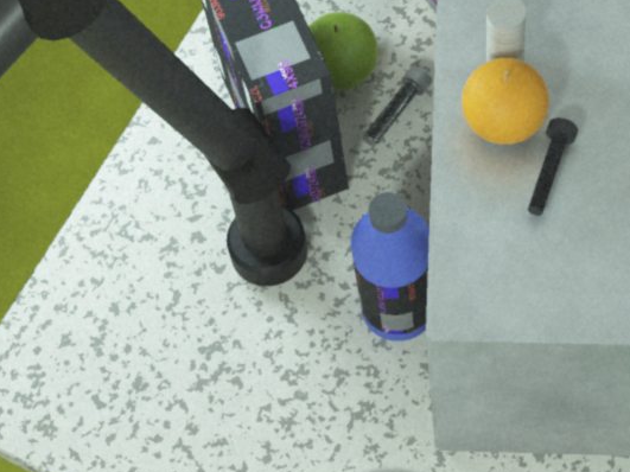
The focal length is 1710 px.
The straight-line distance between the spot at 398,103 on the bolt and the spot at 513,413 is 0.35 metres.
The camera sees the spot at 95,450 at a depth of 1.48 metres.
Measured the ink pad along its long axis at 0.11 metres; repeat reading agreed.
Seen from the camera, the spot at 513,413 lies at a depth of 1.36 metres.
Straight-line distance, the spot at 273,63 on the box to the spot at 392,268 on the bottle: 0.19 metres.
